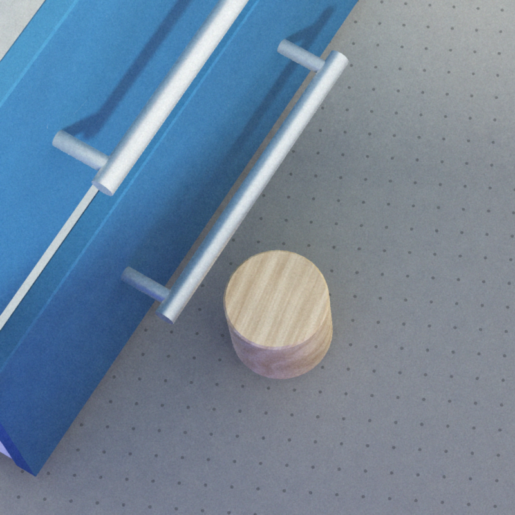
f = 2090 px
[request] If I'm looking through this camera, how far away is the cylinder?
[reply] approximately 42.4 inches
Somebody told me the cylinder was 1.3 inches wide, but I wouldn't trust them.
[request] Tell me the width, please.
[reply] approximately 2.1 inches
